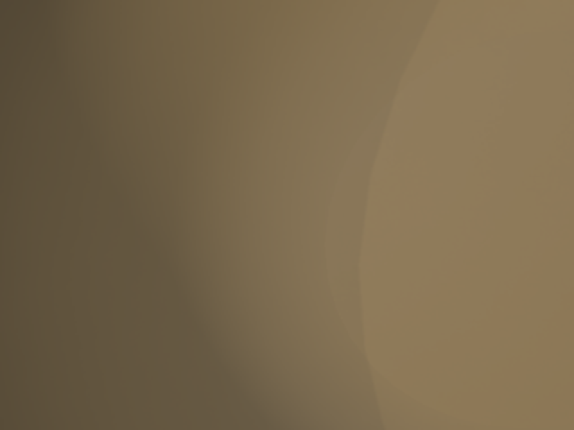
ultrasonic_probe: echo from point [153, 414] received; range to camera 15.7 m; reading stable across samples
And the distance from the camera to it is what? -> 15.7 m can't be right. It looks like about 15.7 cm.
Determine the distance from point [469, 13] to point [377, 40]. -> Roughly 1.4 cm.
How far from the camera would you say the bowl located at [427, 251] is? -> That's 15.7 cm.
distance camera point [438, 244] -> It's 15.6 cm away.
